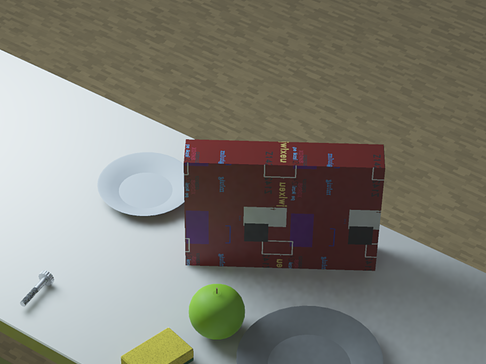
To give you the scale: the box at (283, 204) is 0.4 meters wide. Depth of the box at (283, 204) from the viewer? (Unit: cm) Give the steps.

True size ≈ 40.0 cm (as stated)
Edges: (184, 202), (381, 207)
Size in pixels = sqrt((381 - 184)^2 + (207 - 202)^2) = 197 px
Focal length ≈ 1530 px
Distance = focal length * true size / size in pixels = 1530 * 40.0 / 197 = 310.7 cm
